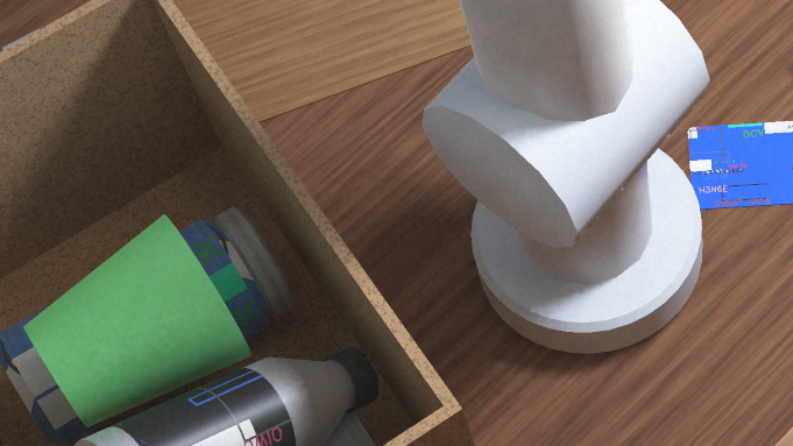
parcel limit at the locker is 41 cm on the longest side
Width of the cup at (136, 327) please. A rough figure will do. Roughly 9 cm.
